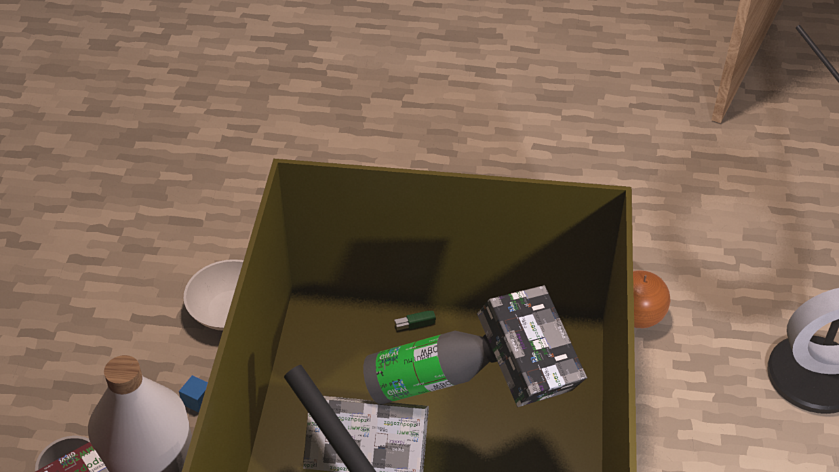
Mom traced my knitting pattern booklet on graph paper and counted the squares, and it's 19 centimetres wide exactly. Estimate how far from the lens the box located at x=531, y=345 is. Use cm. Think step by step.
True size ≈ 7.4 cm
Endpoints: (497, 359), (564, 330)
Apparent size = √((564 − 497)² + (359 − 330)²) = 73 px
Focal length ≈ 1180 px
Depth = focal length × true size / apparent size = 1180 × 7.4 / 73 = 119.6 cm
